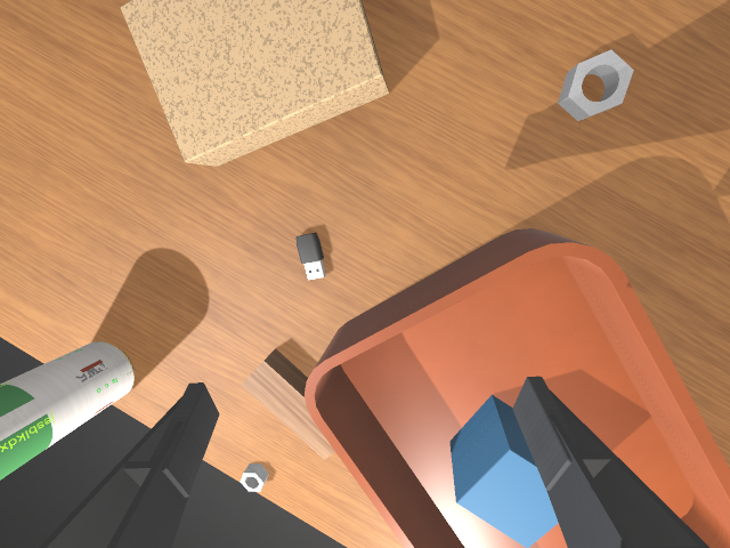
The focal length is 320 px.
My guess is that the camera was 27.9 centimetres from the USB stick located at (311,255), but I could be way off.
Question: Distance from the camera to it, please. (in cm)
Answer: 21.3 centimetres

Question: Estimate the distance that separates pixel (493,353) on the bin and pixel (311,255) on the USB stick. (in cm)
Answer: 13.8 centimetres

